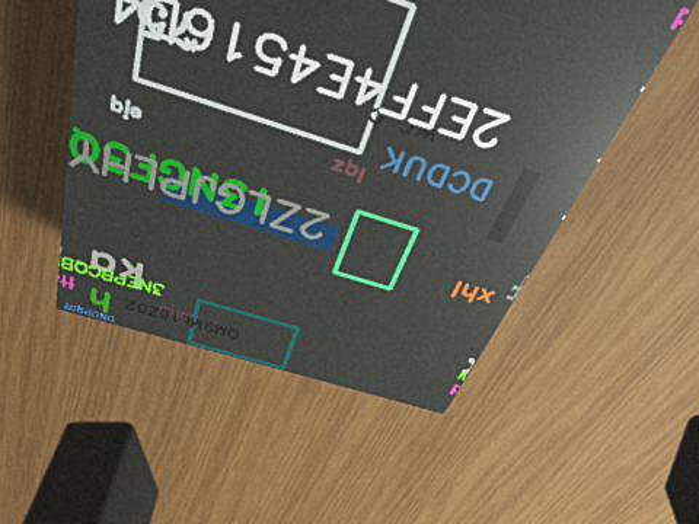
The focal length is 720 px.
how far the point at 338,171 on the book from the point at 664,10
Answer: ~3.9 in
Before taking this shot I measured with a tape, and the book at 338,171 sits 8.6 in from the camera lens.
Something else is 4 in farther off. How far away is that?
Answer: 12.6 in
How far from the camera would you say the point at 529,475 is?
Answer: ~13.9 in
